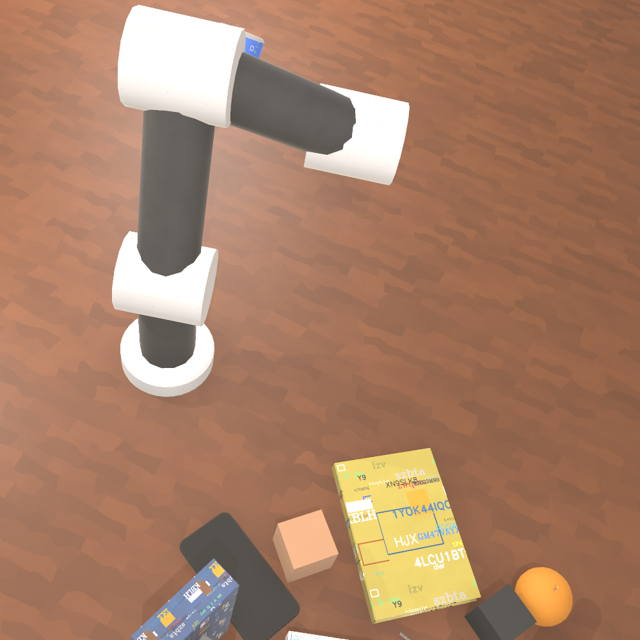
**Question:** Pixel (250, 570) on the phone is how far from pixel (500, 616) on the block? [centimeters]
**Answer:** approx. 30.2 centimeters

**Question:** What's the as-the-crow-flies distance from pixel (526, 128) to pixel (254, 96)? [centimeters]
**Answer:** approx. 90.3 centimeters

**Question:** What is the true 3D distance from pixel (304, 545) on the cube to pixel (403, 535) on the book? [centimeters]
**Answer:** approx. 14.2 centimeters

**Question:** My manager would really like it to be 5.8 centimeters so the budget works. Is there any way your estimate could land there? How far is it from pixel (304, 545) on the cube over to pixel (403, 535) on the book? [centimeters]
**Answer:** approx. 14.2 centimeters

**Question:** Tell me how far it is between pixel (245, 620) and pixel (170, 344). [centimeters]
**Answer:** approx. 35.1 centimeters

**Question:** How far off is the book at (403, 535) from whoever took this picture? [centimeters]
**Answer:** approx. 93.5 centimeters

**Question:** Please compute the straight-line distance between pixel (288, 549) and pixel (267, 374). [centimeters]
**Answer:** approx. 27.9 centimeters

